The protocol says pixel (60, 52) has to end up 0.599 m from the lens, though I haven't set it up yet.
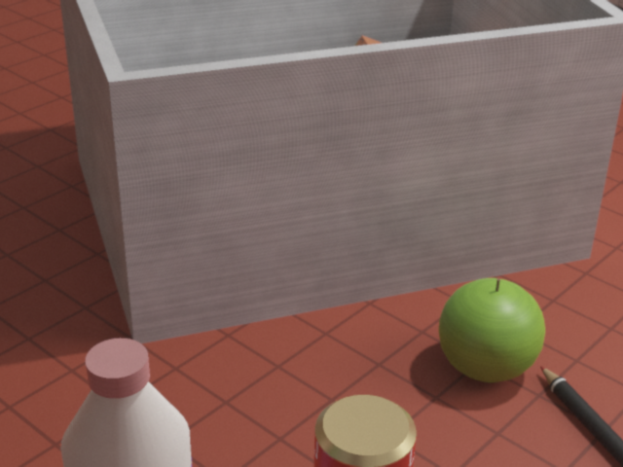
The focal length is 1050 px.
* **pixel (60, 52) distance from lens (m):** 1.257
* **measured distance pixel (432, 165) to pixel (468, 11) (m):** 0.294
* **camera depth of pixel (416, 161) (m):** 0.797
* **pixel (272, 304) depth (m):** 0.826
